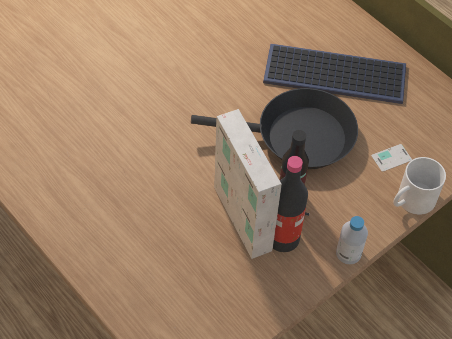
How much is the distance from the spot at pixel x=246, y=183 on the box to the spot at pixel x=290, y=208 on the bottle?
around 0.11 metres
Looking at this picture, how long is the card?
around 0.08 metres
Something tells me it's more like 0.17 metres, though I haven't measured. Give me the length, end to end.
around 0.08 metres
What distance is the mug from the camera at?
around 2.21 metres
